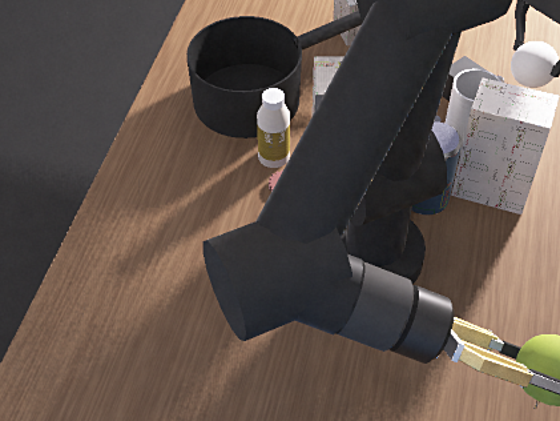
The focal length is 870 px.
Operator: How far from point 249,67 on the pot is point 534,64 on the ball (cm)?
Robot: 43.7 centimetres
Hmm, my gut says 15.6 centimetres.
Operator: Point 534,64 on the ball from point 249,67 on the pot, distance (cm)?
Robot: 43.7 centimetres
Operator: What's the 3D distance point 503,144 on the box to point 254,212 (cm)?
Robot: 34.4 centimetres
